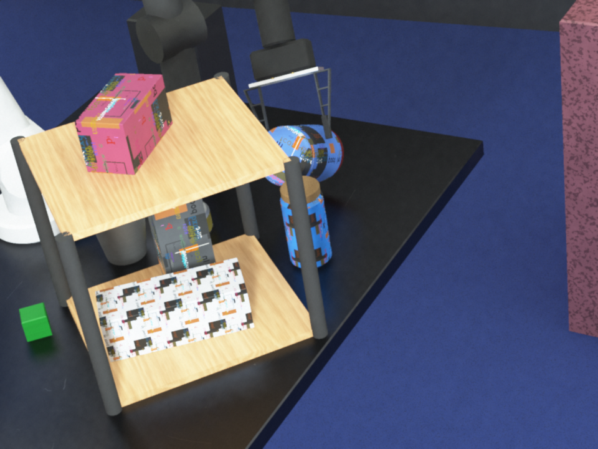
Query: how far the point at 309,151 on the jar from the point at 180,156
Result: ~1ft
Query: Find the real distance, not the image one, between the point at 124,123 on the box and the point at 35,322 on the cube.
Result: ~1.2ft
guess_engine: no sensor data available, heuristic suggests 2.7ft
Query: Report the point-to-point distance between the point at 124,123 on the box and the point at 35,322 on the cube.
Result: ~1.2ft
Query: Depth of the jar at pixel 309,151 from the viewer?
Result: ~6.4ft
